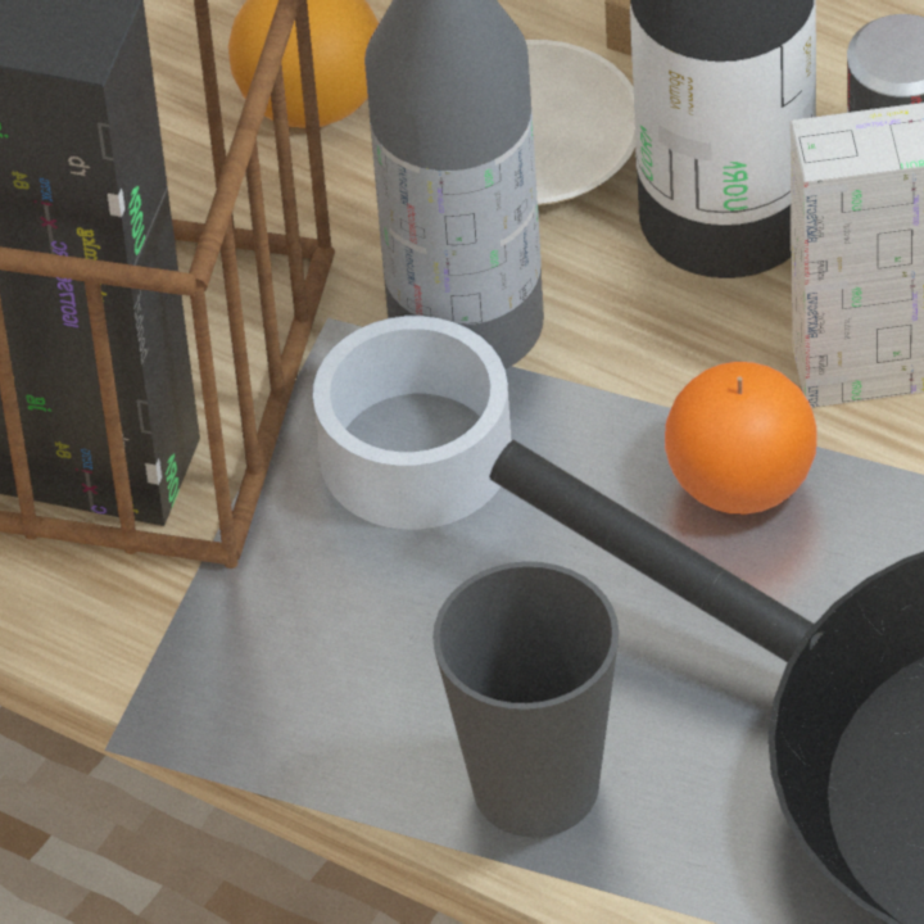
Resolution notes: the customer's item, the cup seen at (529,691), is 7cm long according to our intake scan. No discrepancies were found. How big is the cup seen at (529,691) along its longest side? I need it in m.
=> 0.07 m.
